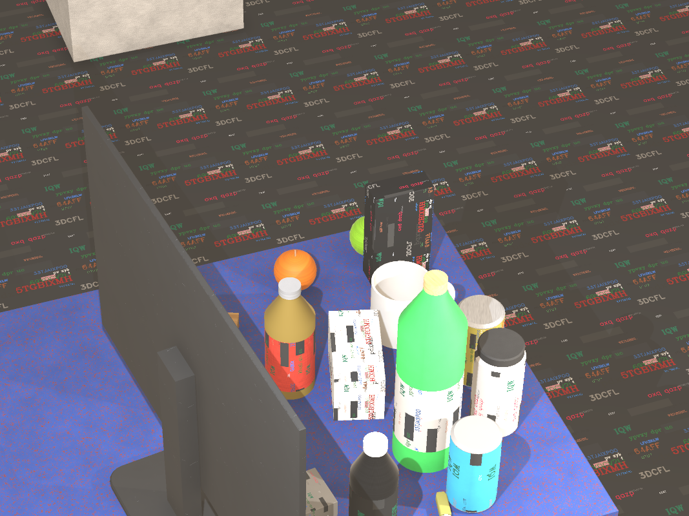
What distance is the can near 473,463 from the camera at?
About 2.4 m.

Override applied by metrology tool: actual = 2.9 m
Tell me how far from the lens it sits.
2.9 m.

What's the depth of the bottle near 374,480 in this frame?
About 2.8 m.

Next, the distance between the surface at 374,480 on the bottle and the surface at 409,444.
About 0.2 m.

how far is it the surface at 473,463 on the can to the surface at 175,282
About 0.6 m.

